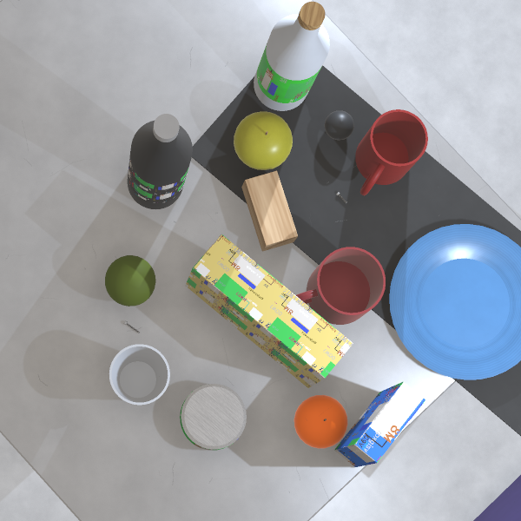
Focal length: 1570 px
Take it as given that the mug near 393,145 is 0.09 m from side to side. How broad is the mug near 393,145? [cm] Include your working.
Real span = 9.0 cm (as stated)
Answer: 9.0 cm
